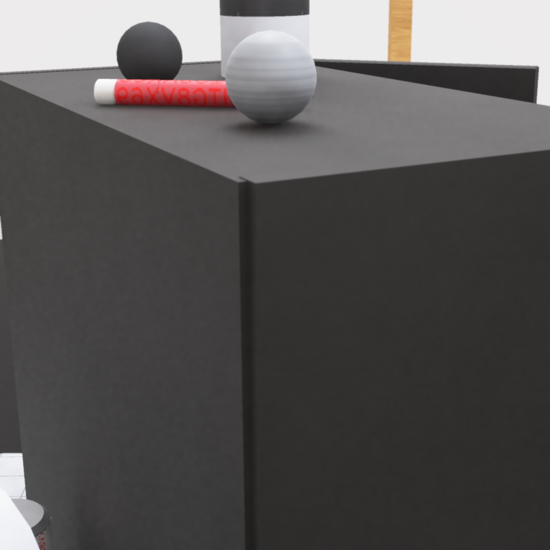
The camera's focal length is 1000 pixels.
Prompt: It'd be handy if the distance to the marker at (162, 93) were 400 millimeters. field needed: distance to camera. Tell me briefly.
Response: The depth is 527 millimeters.

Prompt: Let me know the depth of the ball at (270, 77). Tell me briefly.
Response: The camera is 446 millimeters from the ball at (270, 77).

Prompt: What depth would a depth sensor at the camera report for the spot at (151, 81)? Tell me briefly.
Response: Maybe 531 millimeters.

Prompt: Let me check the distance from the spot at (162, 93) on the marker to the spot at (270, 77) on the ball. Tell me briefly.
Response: Roughly 100 millimeters.

